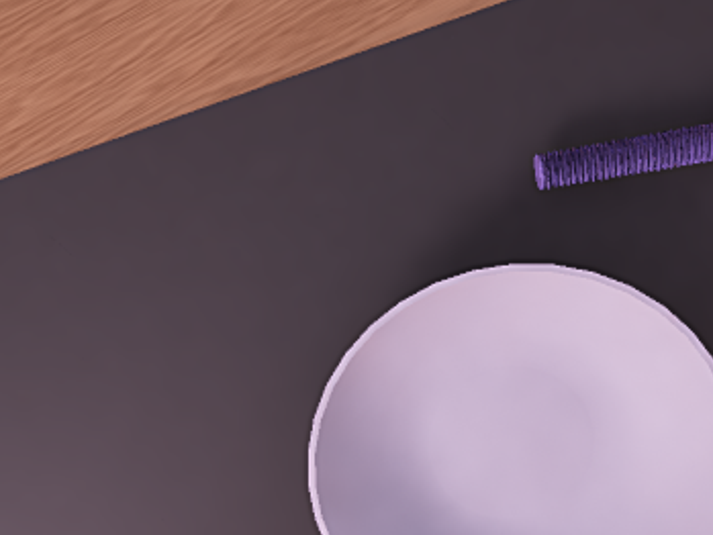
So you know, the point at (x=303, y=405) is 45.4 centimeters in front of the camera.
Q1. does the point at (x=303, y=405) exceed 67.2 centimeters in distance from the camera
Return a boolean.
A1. false

